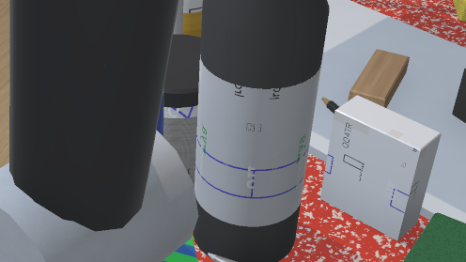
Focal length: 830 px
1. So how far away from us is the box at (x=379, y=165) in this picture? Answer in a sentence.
The range from the camera to the box at (x=379, y=165) is 58.7 centimetres.
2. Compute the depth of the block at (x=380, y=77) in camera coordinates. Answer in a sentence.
The distance between the lens and the block at (x=380, y=77) is 73.6 centimetres.
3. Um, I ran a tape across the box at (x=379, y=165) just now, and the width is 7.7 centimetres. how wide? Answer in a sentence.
For the box at (x=379, y=165), the width is 7.7 centimetres.
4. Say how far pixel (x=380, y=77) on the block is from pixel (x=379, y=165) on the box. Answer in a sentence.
The distance from pixel (x=380, y=77) on the block to pixel (x=379, y=165) on the box is 17.8 centimetres.
